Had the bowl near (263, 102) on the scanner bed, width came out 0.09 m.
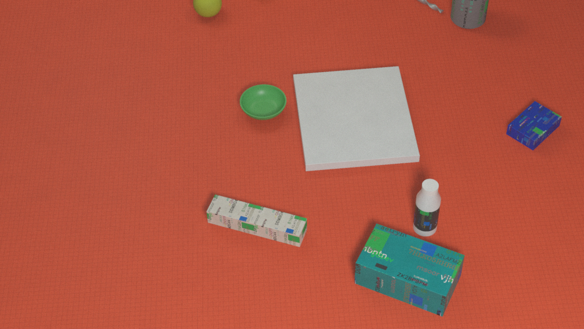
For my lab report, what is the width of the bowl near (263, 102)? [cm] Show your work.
True span = 9.0 cm (from the question)
Answer: 9.0 cm
